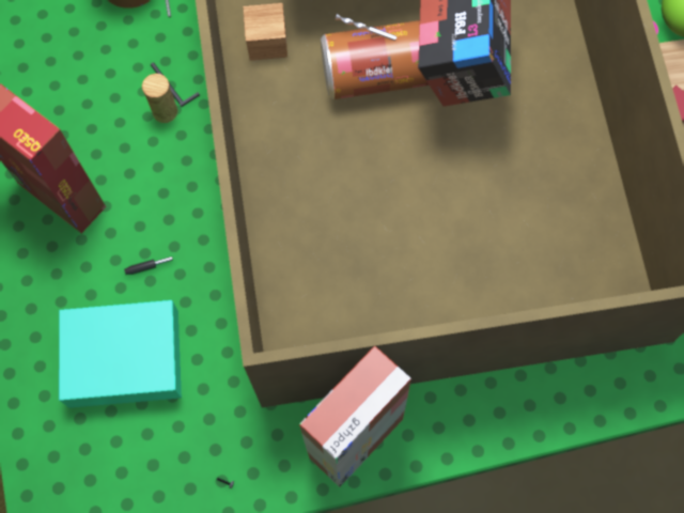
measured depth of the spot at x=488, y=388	102.4cm
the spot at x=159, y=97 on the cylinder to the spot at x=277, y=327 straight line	25.7cm
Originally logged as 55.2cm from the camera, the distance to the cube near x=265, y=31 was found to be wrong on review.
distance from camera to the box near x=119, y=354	100.2cm
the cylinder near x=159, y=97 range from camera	106.9cm
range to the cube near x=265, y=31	110.5cm
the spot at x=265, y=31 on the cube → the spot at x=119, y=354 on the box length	36.2cm
